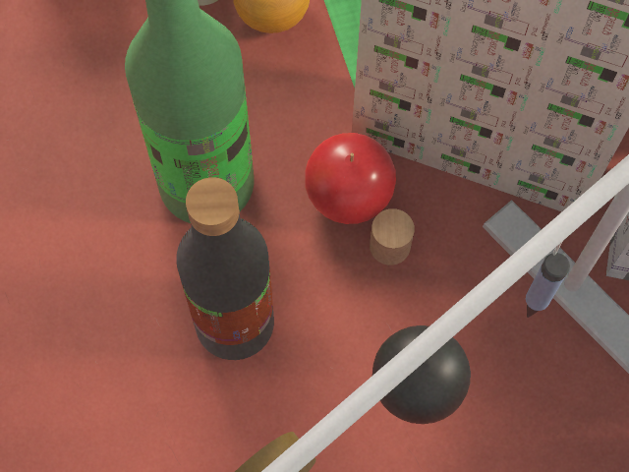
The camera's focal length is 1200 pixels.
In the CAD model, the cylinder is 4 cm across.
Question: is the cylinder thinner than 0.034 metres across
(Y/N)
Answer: N

